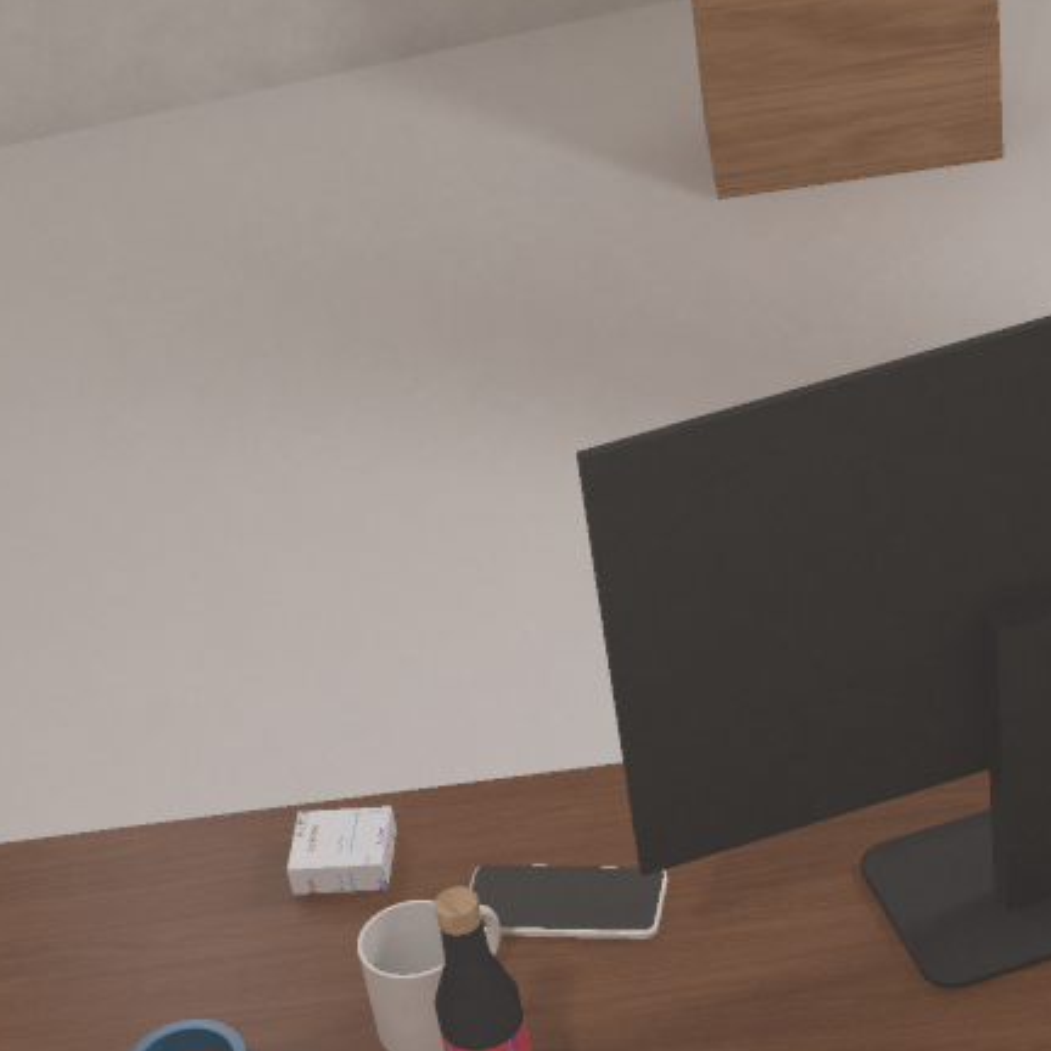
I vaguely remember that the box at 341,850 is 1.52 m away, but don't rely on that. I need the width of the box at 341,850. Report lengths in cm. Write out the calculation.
Depth ≈ 233.1 cm
Edge pixels: (289, 853), (394, 847)
Apparent span = √((394 - 289)² + (853 - 847)²) = 105 px
Focal length ≈ 2880 px
Physical span = depth · apparent span / focal length = 233.1 · 105 / 2880 = 8.5 cm
